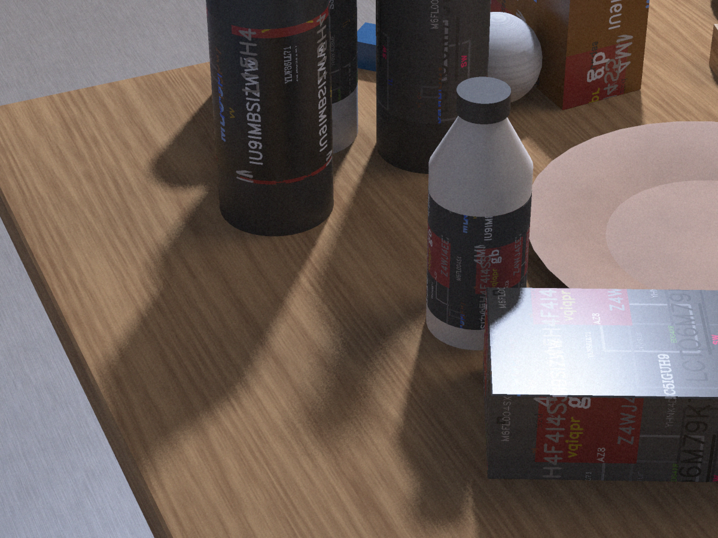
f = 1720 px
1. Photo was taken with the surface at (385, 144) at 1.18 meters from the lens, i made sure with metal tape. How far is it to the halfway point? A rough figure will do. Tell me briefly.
It works out to 0.59 meters.
